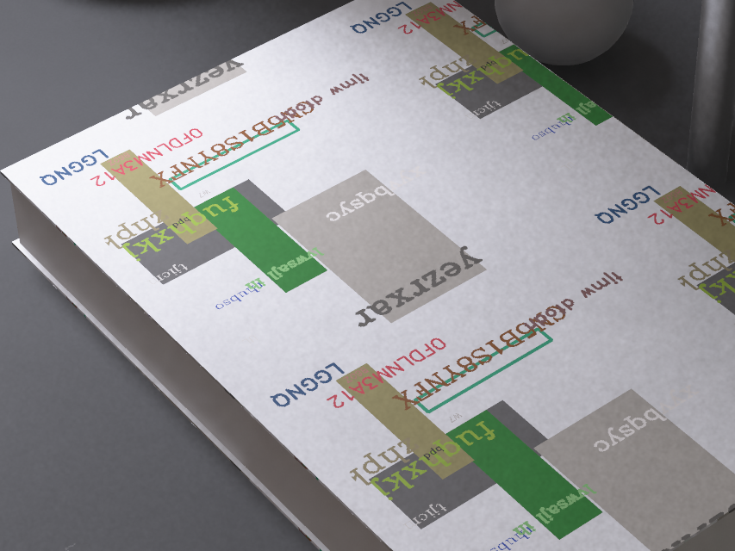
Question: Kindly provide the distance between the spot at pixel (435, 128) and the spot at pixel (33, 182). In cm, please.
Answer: ~11.4 centimeters

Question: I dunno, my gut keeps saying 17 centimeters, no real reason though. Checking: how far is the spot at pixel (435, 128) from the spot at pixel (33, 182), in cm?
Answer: ~11.4 centimeters

